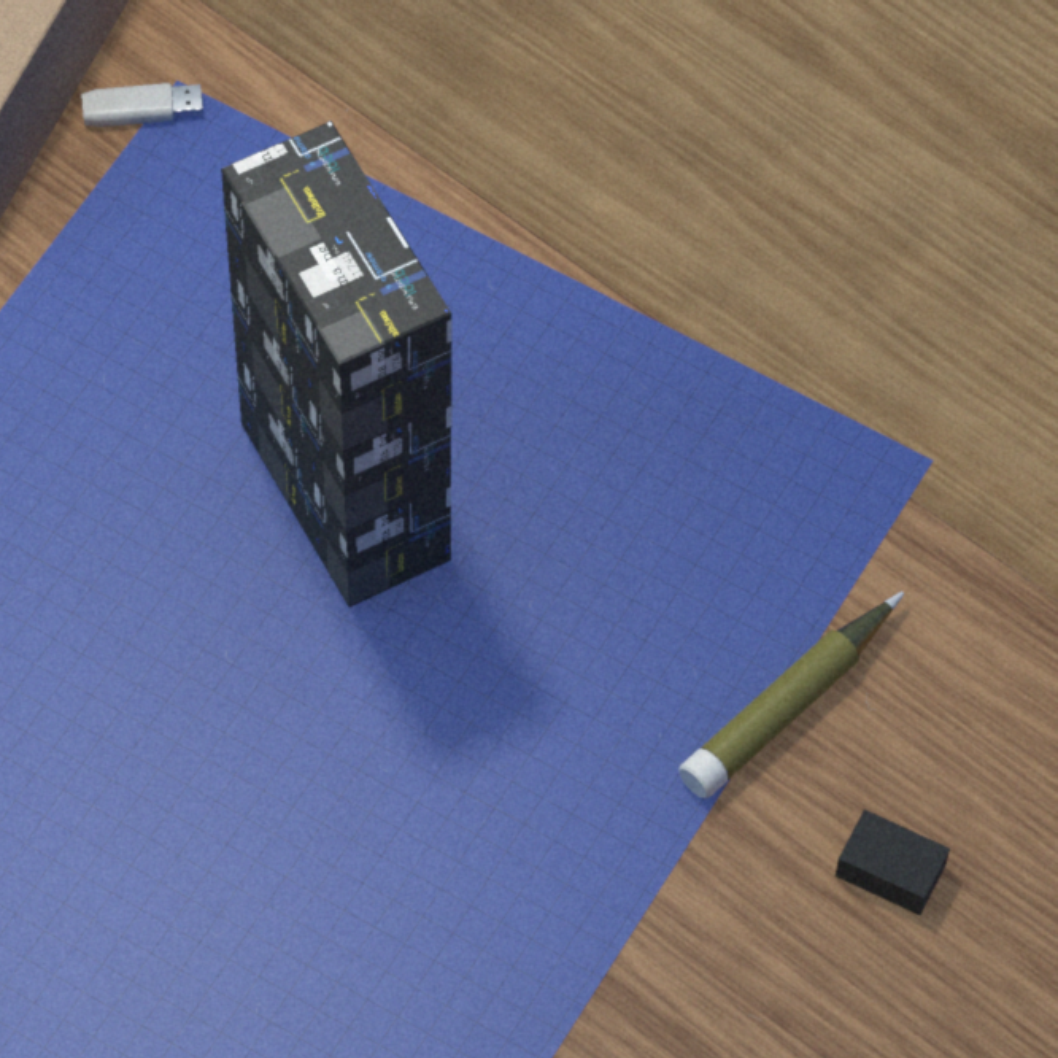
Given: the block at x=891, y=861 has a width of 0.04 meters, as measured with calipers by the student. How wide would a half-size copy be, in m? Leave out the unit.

0.02

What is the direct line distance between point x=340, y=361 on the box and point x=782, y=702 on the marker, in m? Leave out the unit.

0.26

